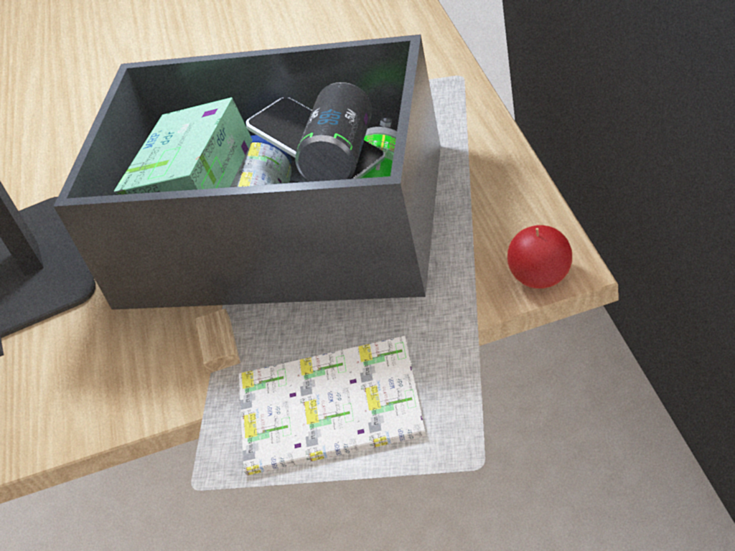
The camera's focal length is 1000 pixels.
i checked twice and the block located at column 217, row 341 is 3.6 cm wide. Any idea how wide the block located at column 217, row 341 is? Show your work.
Physical size = 3.6 cm (from the question)
There's nothing to calculate: the width is 3.6 cm.
